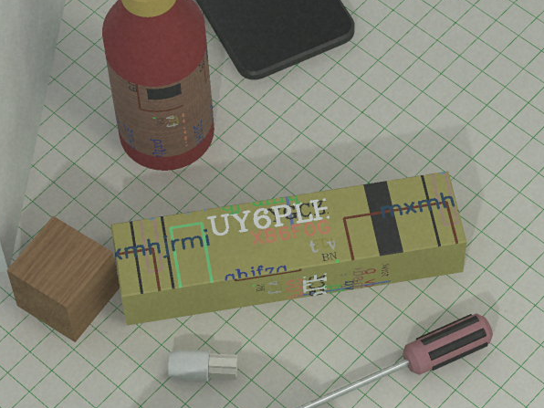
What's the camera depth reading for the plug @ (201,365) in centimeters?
Maybe 103.3 cm.
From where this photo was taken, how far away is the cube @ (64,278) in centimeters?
103 cm or so.
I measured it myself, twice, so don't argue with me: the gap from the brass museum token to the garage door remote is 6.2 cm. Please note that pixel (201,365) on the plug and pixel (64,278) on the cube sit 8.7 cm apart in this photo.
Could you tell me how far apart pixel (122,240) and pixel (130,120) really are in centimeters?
I get 7.2 cm.
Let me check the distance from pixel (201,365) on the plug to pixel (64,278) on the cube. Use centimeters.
Using the given value, 8.7 cm.
